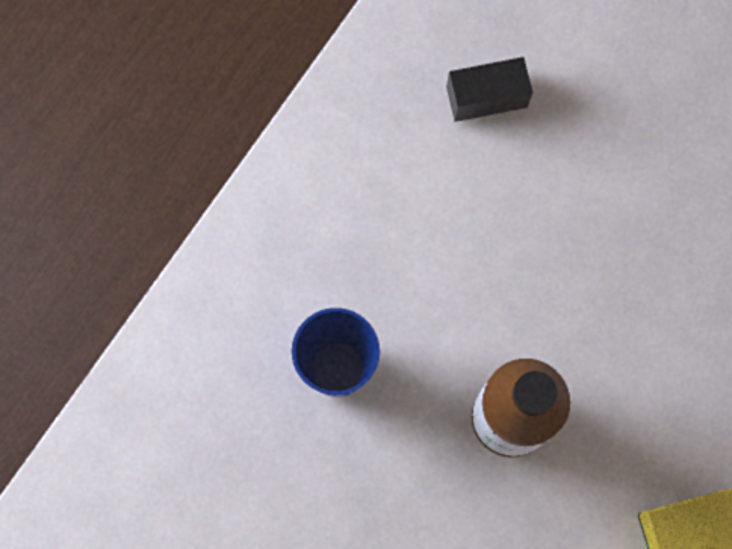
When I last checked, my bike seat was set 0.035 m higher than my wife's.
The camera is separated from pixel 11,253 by 1.727 m.
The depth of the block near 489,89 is 1.054 m.
